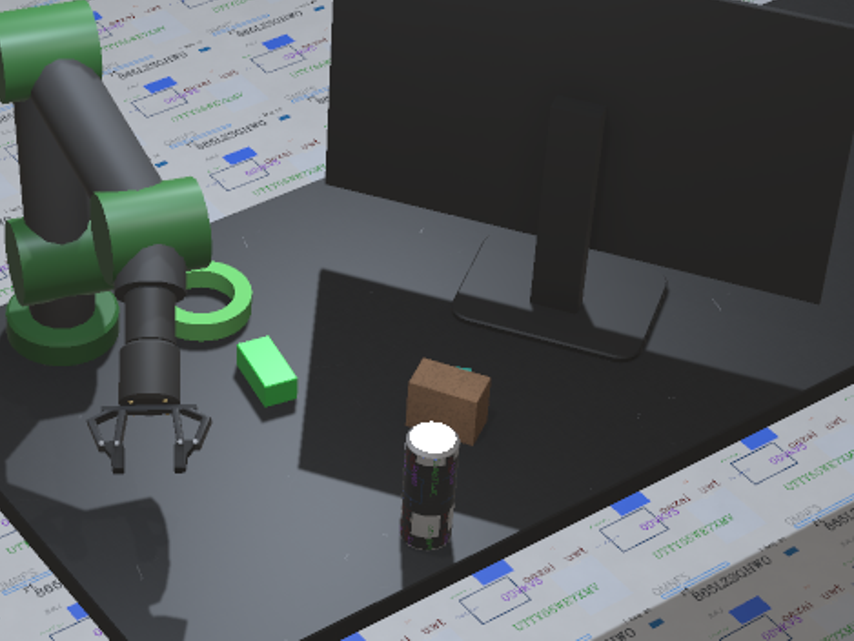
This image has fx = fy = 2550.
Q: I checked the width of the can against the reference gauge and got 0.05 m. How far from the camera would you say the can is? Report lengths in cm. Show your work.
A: Real size ≈ 5.0 cm (from the question)
Edge pixels: (402, 484), (453, 488)
Size in the image = √((453 − 402)² + (488 − 484)²) = 51 px
Distance from the camera = focal length × real size ÷ size in the image = 2550 × 5.0 ÷ 51 = 250.0 cm
